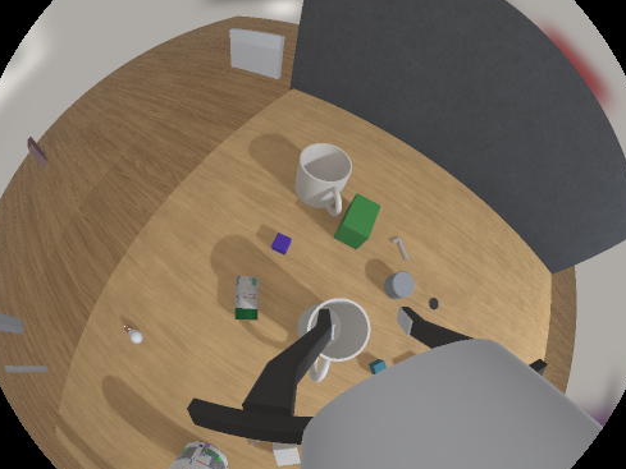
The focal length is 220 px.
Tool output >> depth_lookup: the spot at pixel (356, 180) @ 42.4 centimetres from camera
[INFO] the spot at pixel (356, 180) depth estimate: 42.4 centimetres
